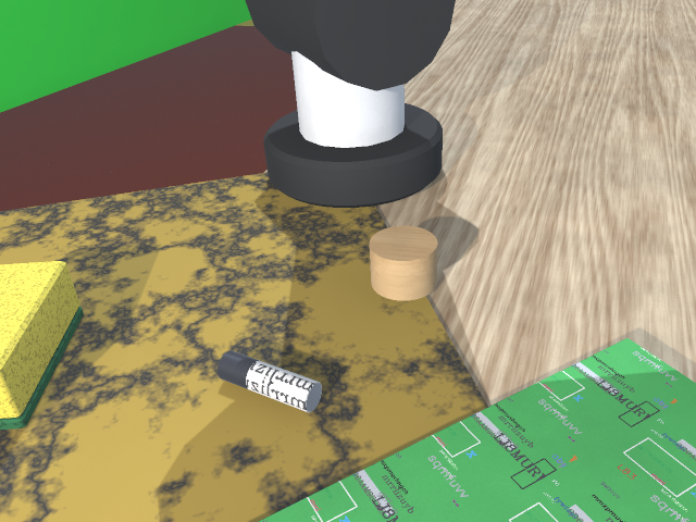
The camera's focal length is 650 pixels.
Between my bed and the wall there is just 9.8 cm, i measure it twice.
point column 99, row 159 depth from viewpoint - 300.7 cm
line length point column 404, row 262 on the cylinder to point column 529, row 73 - 43.4 cm
